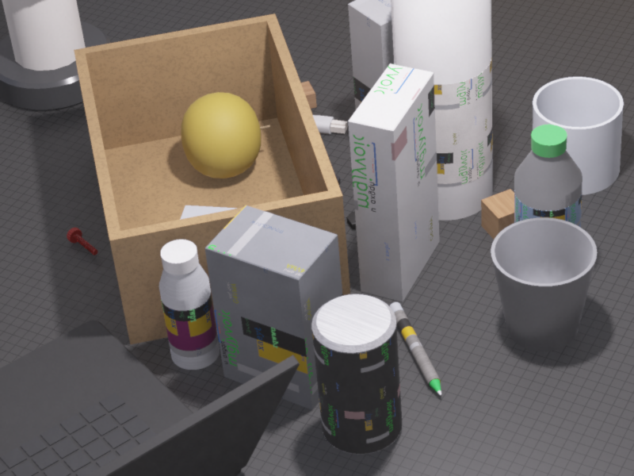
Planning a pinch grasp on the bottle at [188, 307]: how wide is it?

0.04 meters.

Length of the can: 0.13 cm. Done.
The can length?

Roughly 0.13 meters. The 0.13 cm figure must have the wrong number or unit.

